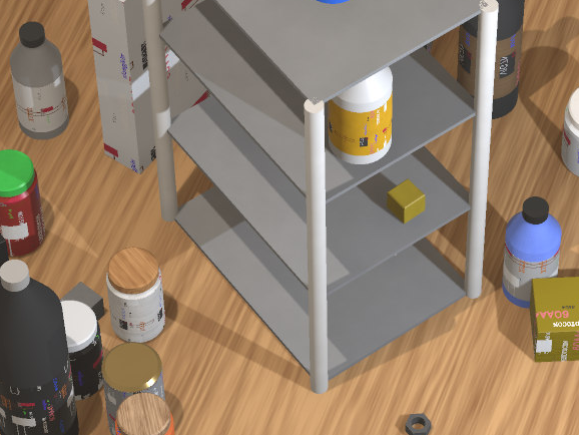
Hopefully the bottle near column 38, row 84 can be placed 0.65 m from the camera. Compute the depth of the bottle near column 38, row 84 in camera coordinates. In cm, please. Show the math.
True size: about 6.0 cm
Opposite edges: (13, 84), (63, 77)
Size in pixels = sqrt((63 - 13)^2 + (84 - 77)^2) = 50 px
Focal length: about 2900 px
Distance from the camera = focal length * true size / size in pixels = 2900 * 6.0 / 50 = 348.0 cm
